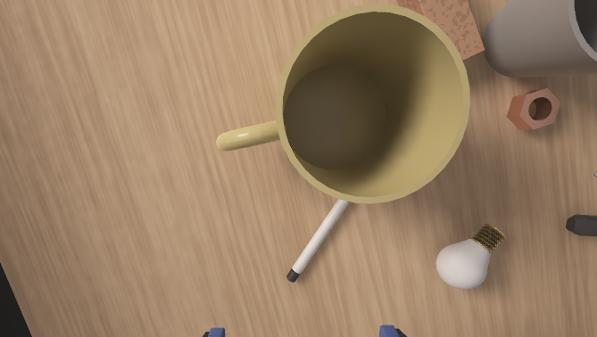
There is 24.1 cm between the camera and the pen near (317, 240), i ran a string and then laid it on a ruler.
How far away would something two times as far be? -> 48.2 cm
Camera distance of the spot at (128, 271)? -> roughly 24.5 cm
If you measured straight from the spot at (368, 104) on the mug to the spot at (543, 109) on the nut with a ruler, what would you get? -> roughly 12.8 cm
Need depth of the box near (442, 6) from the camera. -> roughly 20.6 cm
